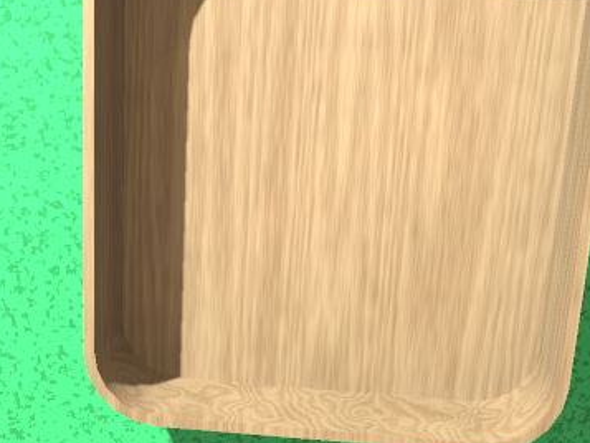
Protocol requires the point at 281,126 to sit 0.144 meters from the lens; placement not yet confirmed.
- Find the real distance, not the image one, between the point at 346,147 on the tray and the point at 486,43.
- Close to 0.071 meters.
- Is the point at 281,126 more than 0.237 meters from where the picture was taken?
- yes
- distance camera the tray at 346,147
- It's 0.385 meters away.
